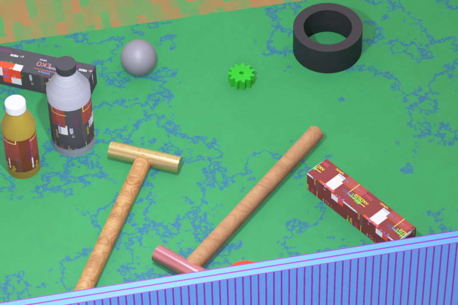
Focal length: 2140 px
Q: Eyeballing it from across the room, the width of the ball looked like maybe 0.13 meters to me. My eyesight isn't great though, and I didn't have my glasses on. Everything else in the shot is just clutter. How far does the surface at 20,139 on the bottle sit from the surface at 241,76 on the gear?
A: ~0.38 meters
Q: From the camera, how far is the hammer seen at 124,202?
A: ~3.13 meters
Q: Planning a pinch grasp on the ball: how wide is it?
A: ~0.06 meters
